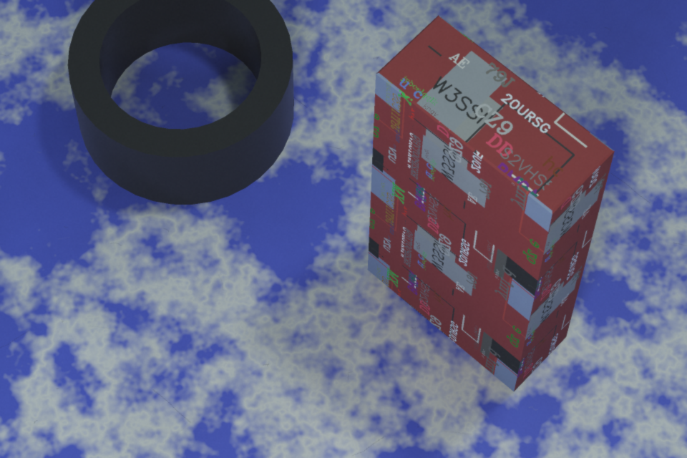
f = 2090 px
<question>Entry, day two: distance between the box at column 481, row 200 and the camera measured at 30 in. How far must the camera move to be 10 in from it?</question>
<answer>20 in</answer>
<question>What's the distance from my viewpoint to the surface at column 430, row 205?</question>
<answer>31.5 in</answer>
